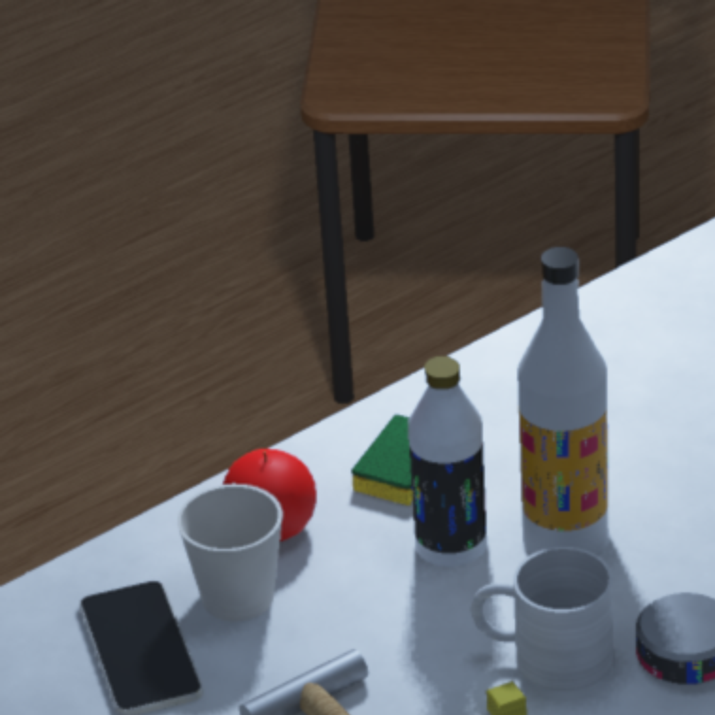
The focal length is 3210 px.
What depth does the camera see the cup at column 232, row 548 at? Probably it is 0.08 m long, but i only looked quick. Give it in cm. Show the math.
Real size ≈ 11.4 cm
Edge pixels: (229, 485), (229, 619)
Size in pixels = 619 − 485 = 134 px
Distance from the camera = focal length × real size / size in pixels = 3210 × 11.4 / 134 = 273.1 cm
